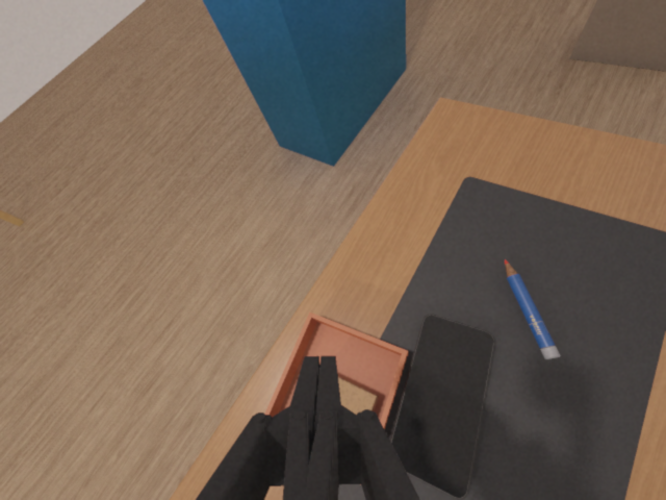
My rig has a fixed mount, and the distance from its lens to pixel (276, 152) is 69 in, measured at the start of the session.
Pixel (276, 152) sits 69 in from the camera.
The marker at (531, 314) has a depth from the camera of 11.1 in.
